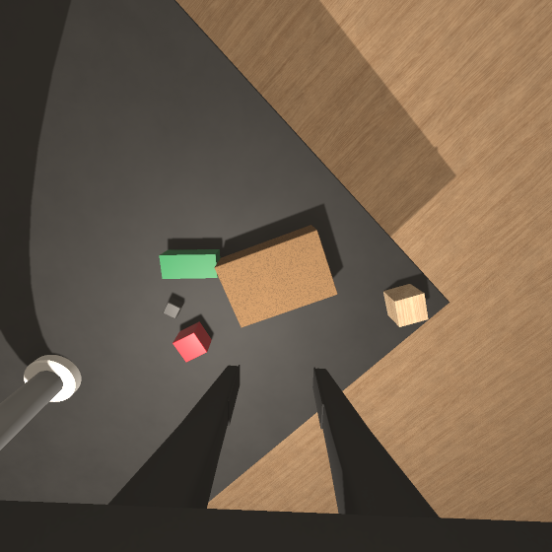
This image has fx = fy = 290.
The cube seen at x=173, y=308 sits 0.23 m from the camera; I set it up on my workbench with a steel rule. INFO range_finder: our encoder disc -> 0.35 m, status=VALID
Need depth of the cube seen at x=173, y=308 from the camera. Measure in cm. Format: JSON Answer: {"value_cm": 23}
